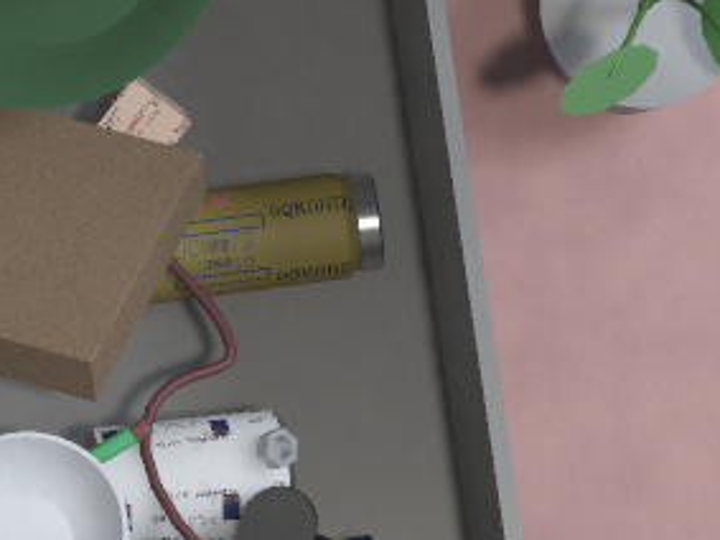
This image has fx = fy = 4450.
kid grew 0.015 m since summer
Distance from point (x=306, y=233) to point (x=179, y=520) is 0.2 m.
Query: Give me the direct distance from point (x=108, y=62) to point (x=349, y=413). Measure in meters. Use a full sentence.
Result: The 3D distance between point (x=108, y=62) and point (x=349, y=413) comes to 0.29 m.
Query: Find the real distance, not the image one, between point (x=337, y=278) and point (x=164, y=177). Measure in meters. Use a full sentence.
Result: The distance from point (x=337, y=278) to point (x=164, y=177) is 0.16 m.
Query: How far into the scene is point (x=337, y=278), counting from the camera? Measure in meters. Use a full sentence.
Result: Along the camera's viewing axis, point (x=337, y=278) is 2.55 m out.
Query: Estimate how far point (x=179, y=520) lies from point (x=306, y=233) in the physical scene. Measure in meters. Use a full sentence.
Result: The straight-line distance between point (x=306, y=233) and point (x=179, y=520) is 0.2 m.
